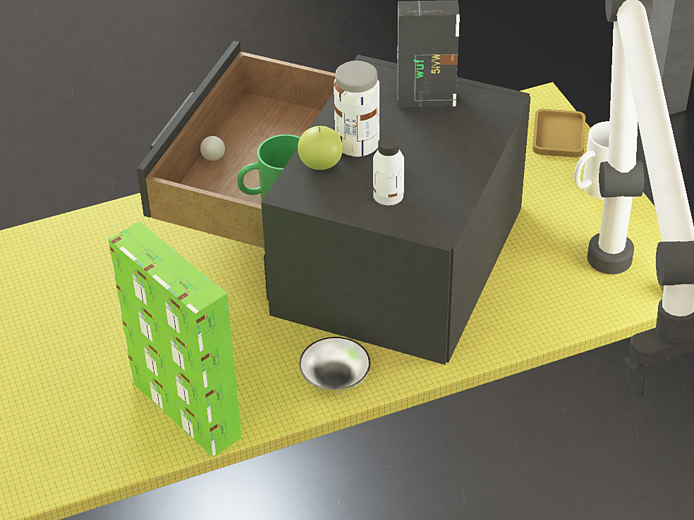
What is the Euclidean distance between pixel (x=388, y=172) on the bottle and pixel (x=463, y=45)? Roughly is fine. 2 m
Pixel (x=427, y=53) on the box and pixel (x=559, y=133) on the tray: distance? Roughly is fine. 0.5 m
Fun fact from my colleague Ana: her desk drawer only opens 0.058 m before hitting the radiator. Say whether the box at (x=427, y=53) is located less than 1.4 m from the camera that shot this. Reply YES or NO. NO
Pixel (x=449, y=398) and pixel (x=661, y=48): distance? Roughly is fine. 1.1 m
